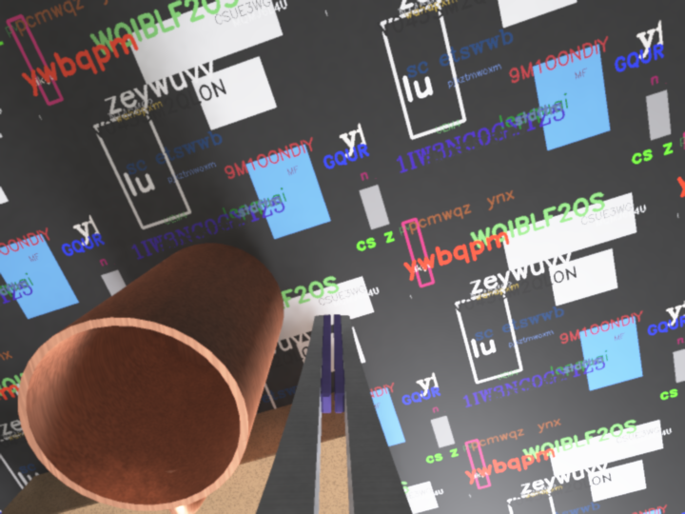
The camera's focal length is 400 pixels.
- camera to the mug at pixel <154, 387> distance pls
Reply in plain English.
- Depth: 22 centimeters.
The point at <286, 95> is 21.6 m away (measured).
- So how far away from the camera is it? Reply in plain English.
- That 21.6 m doesn't fit this picture. I'd estimate 21.6 centimeters.
